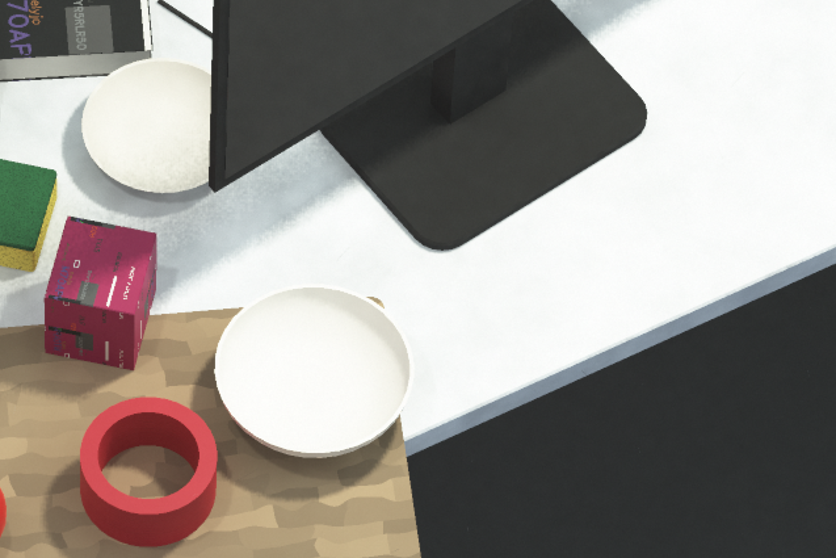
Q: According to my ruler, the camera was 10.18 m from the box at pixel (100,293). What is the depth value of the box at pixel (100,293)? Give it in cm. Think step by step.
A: Depth ≈ 1018.0 cm (your figure)
There's nothing to calculate: the depth is 1018.0 cm.
